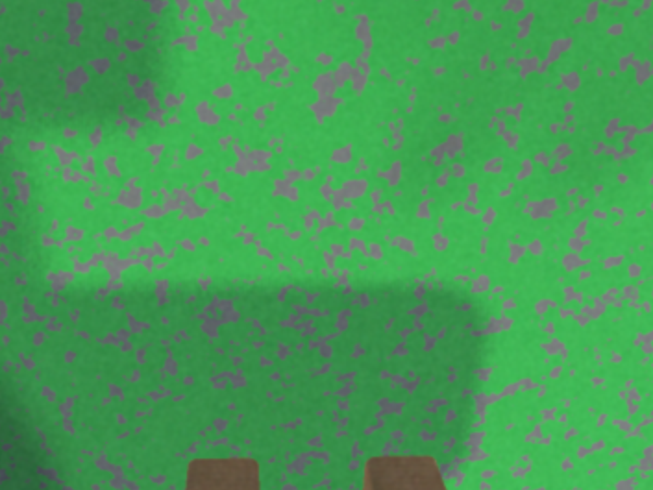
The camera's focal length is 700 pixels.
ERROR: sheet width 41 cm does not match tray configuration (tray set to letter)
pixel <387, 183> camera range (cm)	14
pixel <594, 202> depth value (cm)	15
